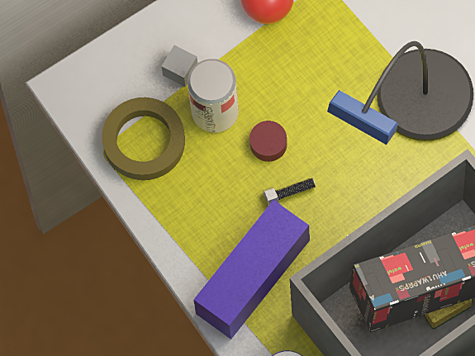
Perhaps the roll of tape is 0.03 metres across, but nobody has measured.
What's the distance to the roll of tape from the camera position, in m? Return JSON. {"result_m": 4.75}
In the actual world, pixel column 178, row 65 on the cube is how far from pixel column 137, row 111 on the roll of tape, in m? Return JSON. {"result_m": 0.09}
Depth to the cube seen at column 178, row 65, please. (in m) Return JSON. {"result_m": 4.76}
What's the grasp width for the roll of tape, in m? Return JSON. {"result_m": 0.11}
